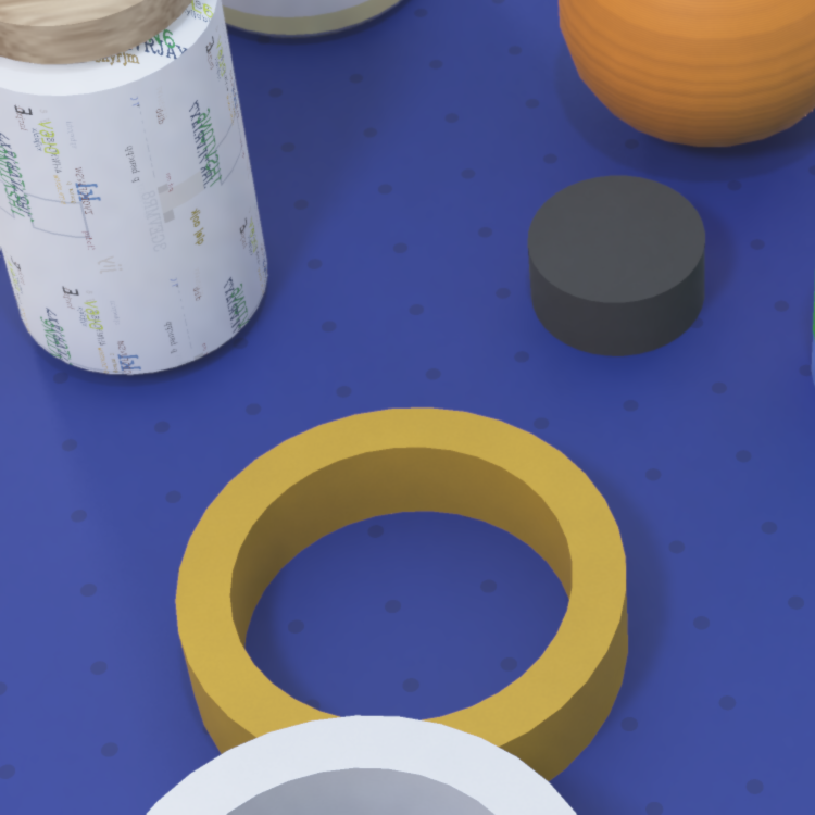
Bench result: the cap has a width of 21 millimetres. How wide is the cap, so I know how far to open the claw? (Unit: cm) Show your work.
Real size = 2.1 cm (from the question)
No estimate is needed, so the answer is 2.1 cm.
